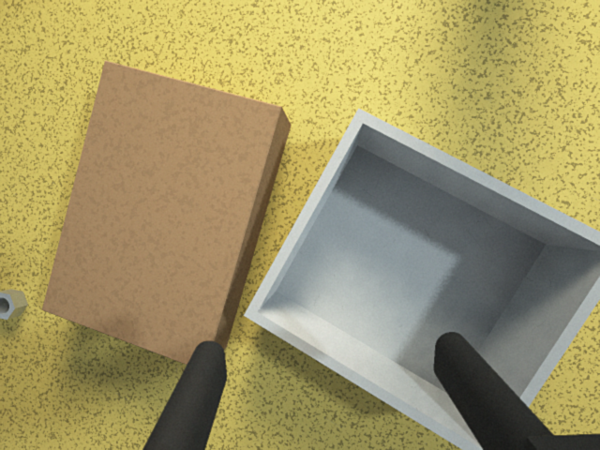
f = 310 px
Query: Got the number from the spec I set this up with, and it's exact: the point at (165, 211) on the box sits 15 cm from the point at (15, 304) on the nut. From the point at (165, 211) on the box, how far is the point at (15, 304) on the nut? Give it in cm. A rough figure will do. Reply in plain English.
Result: Straight line: 15 cm.
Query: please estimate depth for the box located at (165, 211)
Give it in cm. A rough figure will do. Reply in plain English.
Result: The depth is 18 cm.
